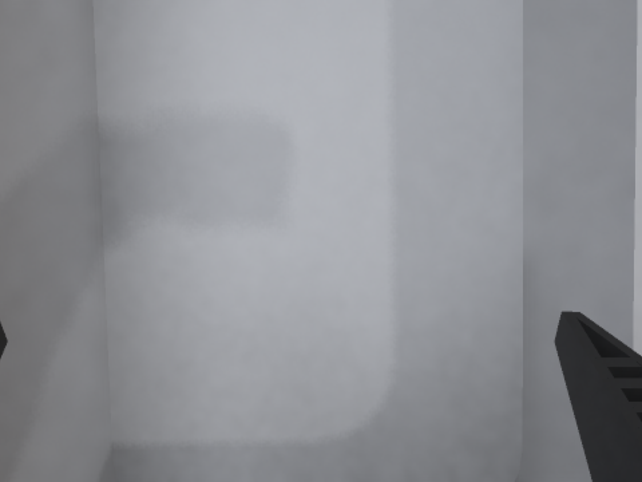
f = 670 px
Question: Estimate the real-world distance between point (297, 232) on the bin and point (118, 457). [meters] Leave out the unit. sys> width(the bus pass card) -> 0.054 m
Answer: 0.083

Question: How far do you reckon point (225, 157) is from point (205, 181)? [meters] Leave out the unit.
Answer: 0.009

